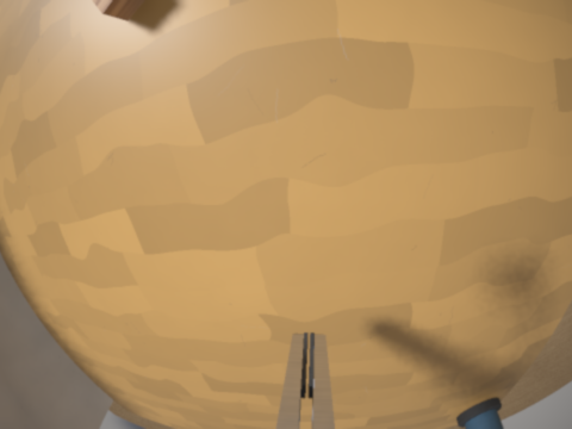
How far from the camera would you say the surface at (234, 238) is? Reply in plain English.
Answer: The camera is 0.158 metres from the surface at (234, 238).
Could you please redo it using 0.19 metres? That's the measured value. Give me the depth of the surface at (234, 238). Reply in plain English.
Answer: It's 0.19 metres.
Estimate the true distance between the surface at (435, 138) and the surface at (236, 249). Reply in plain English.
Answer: Straight line: 0.166 metres.
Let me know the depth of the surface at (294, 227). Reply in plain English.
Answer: Depth: 0.179 metres.
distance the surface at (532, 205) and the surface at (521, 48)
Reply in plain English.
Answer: Straight line: 0.133 metres.
